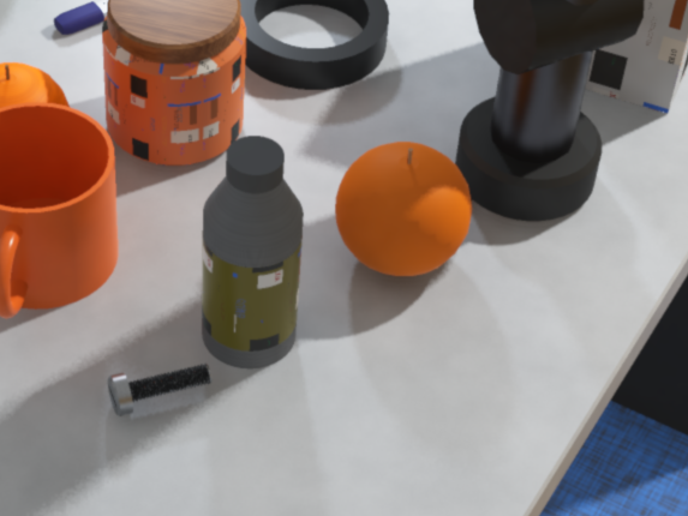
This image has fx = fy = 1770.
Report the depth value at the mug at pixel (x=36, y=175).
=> about 105.1 centimetres
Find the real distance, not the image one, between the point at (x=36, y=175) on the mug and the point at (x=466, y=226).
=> about 25.7 centimetres
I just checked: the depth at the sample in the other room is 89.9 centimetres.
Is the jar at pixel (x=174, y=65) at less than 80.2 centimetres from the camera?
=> no
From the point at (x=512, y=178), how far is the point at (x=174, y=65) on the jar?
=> about 21.1 centimetres
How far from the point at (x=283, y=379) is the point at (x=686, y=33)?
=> about 34.8 centimetres
